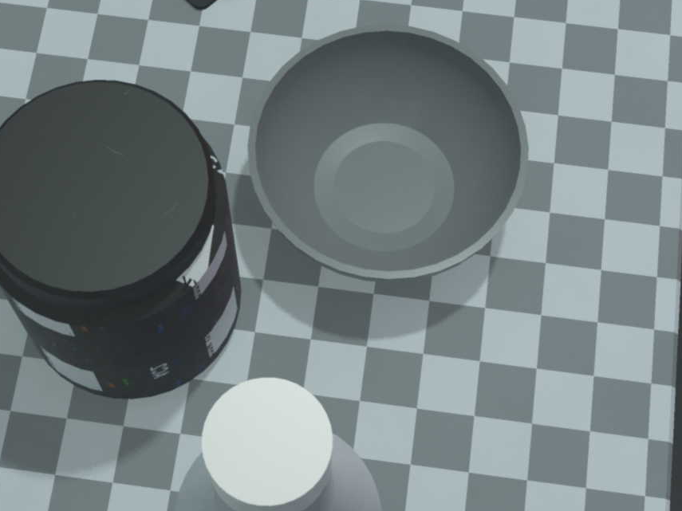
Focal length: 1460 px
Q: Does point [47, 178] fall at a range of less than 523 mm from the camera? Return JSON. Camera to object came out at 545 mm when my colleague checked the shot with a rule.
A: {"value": false}
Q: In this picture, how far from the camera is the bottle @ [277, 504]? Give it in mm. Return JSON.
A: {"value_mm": 371}
